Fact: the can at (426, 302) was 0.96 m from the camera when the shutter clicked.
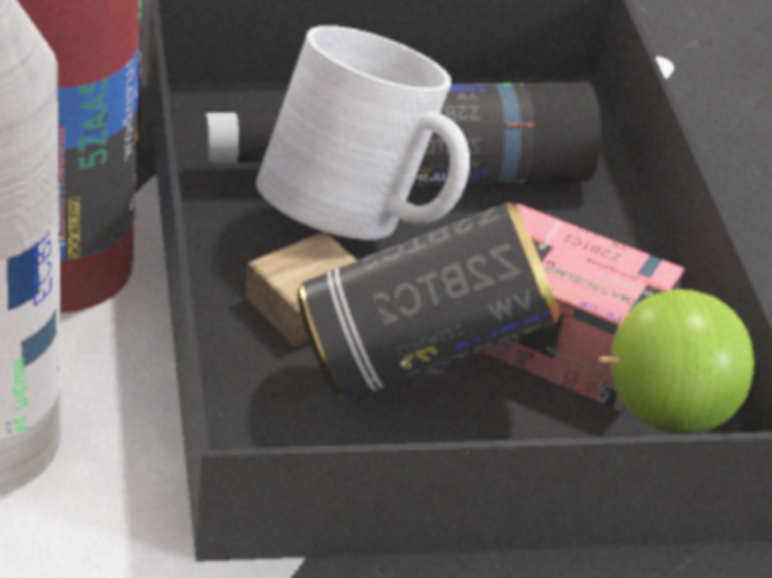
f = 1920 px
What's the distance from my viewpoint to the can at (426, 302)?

You said it's 0.96 m.

